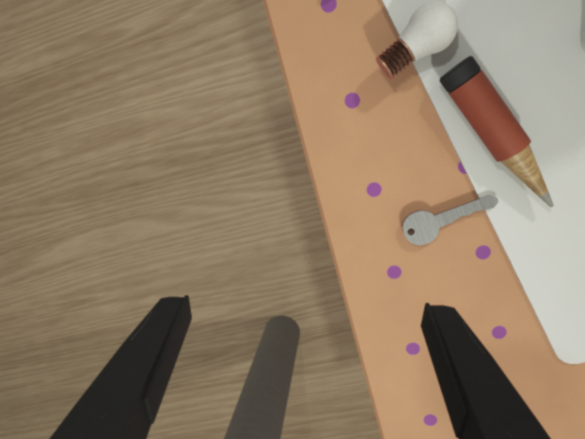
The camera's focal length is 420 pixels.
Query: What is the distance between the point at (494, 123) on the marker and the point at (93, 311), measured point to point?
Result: 1.128m
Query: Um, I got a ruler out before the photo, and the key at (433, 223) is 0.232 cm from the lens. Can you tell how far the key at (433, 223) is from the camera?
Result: Roughly 0.232m. The 0.232 cm figure must have the wrong number or unit.
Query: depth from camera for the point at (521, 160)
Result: 0.208m
